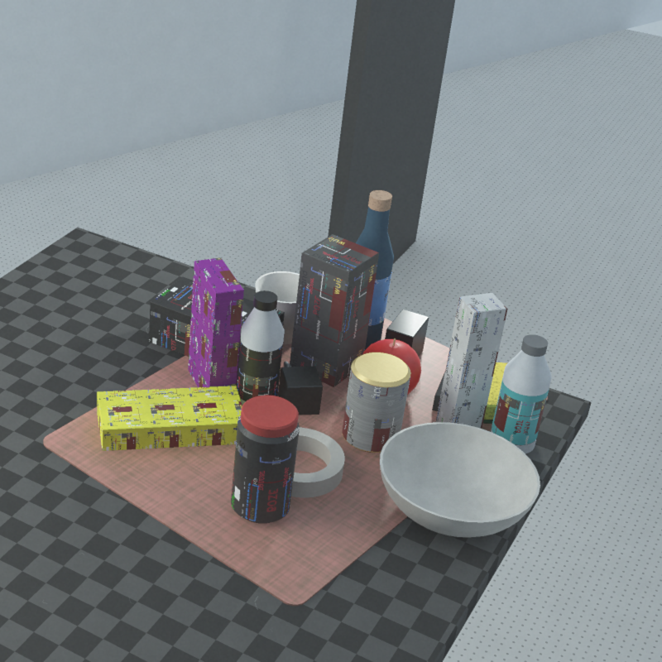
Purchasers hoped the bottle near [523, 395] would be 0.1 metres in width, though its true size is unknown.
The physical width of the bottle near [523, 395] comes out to 0.06 metres.
